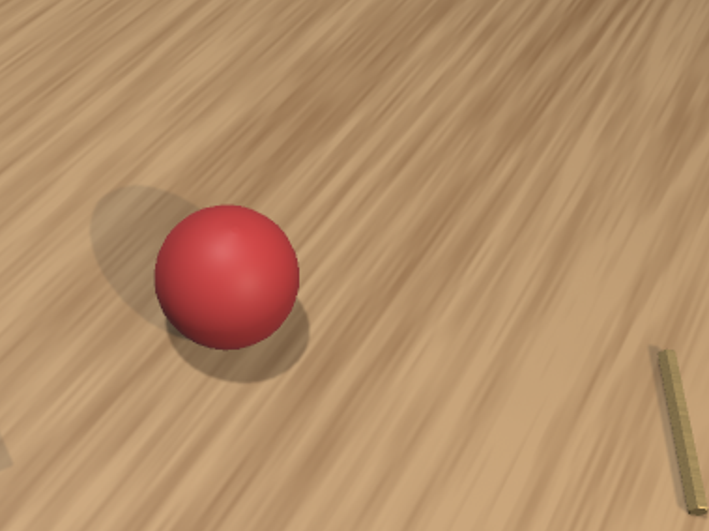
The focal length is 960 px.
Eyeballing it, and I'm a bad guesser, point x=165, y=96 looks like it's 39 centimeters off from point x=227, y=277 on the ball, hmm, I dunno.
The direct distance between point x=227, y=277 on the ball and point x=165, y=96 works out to 11 centimeters.
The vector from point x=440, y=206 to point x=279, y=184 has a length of 5 centimeters.
